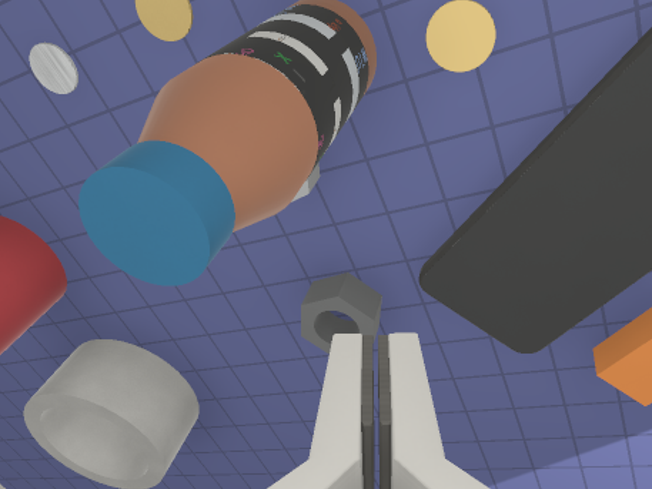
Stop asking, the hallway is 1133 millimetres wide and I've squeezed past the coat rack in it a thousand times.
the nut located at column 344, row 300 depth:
268 millimetres
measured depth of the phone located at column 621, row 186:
208 millimetres
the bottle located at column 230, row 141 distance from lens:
128 millimetres
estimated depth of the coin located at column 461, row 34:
201 millimetres
